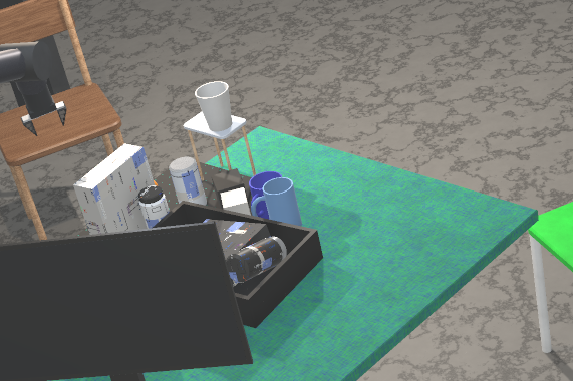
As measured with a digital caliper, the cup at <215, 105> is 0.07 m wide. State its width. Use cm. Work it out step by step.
True size = 7.0 cm (given)
Answer: 7.0 cm
